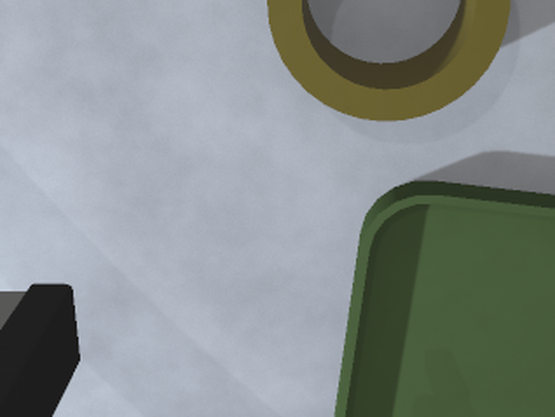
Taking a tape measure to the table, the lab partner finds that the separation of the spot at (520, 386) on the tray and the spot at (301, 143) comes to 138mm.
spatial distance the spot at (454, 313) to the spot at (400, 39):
114mm
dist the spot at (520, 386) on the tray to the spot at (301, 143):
138mm
